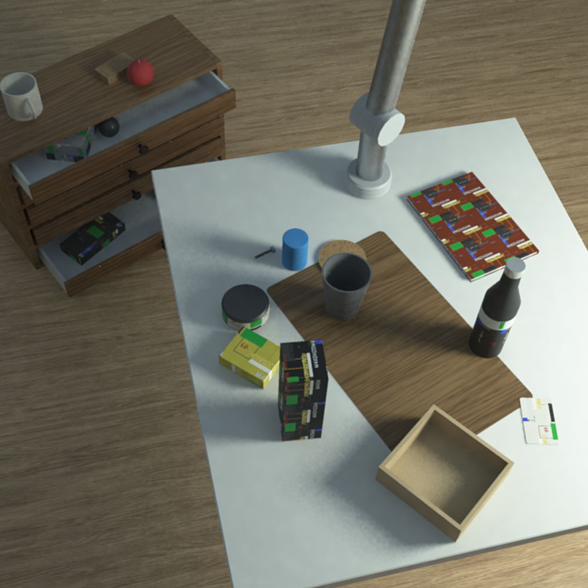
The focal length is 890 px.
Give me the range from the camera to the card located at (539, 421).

About 150 centimetres.

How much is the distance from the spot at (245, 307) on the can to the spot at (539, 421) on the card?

Around 54 centimetres, point to point.

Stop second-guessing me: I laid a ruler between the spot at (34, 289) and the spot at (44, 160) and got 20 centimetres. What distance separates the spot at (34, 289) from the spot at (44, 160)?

It's 20 centimetres.

